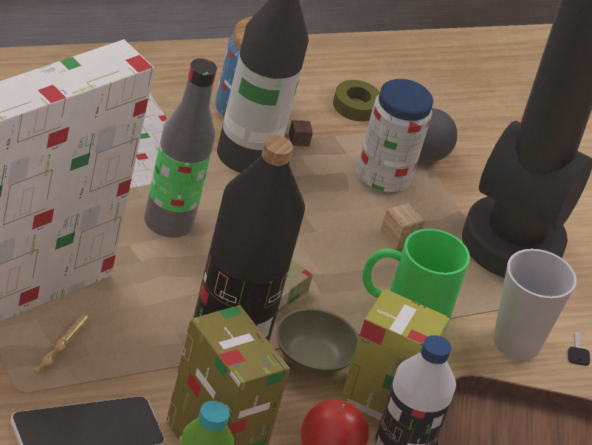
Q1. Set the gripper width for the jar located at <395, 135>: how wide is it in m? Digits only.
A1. 0.07

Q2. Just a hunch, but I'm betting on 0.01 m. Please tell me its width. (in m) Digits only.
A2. 0.07

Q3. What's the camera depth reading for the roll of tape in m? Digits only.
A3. 3.14

